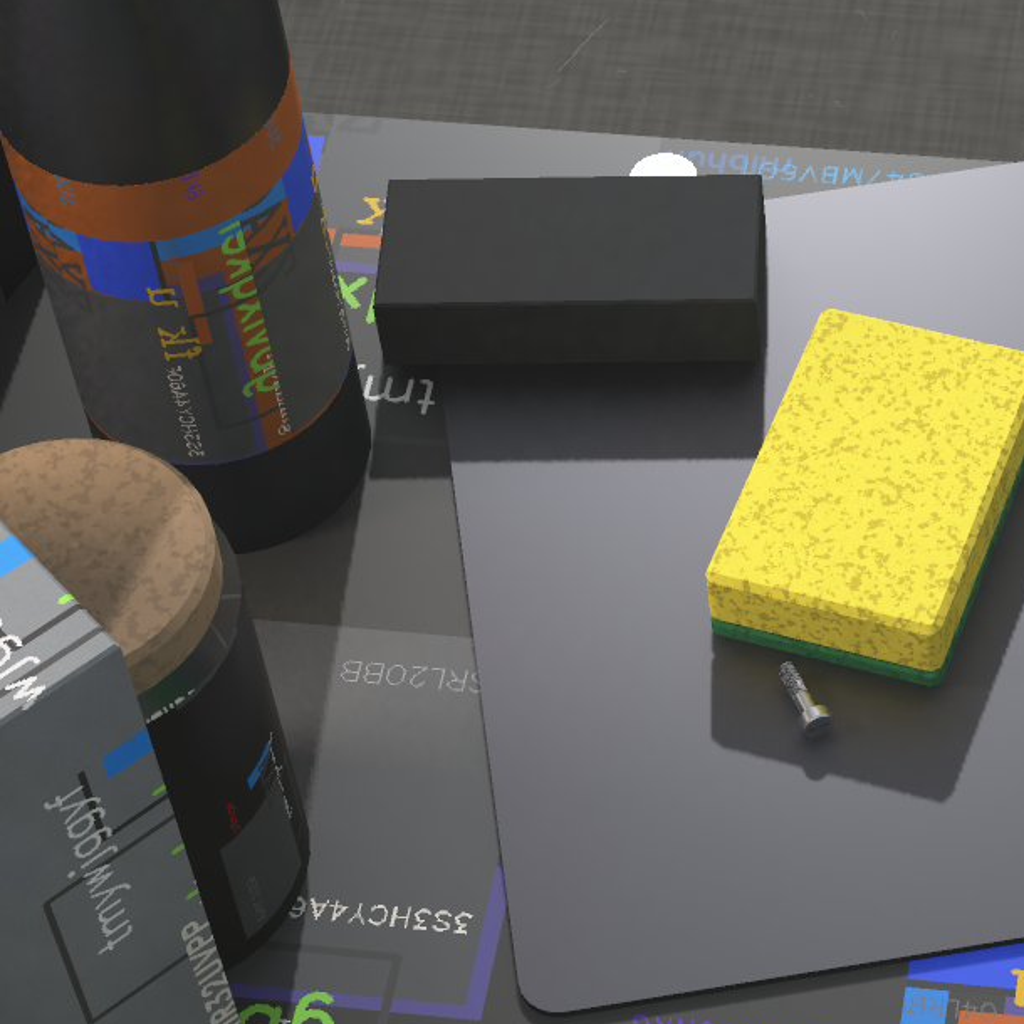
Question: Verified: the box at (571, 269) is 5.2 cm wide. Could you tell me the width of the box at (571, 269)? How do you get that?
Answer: True size ≈ 5.2 cm (as stated)
So the width is 5.2 cm.
